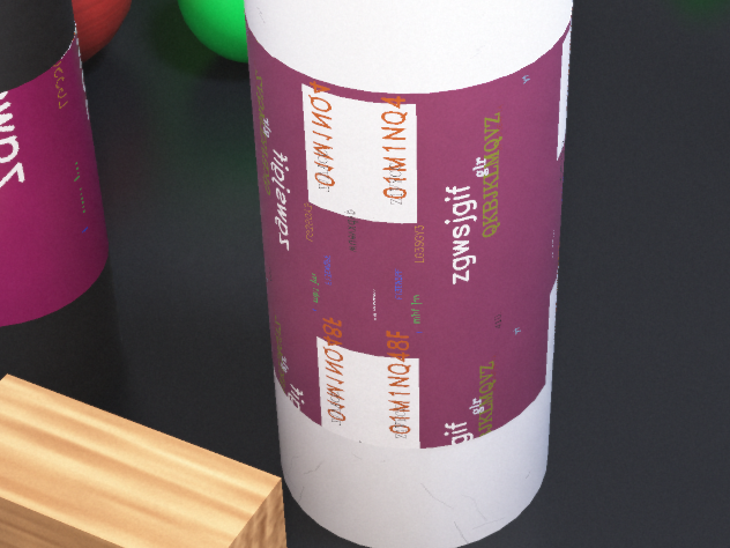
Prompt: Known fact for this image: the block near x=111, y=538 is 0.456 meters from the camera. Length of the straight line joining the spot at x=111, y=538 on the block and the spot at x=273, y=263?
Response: around 0.083 meters

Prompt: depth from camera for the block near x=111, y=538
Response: 0.456 meters

